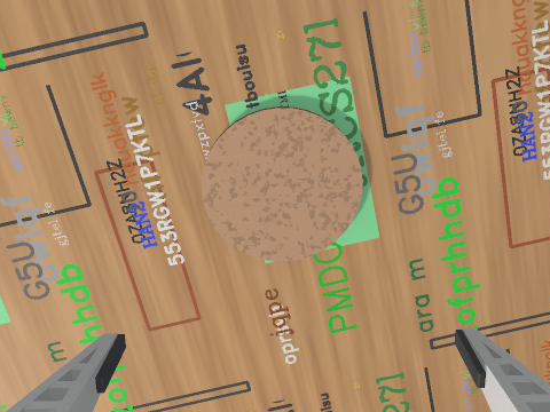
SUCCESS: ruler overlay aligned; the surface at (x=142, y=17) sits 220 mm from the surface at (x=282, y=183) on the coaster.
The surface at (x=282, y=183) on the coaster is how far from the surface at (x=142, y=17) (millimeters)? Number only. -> 220
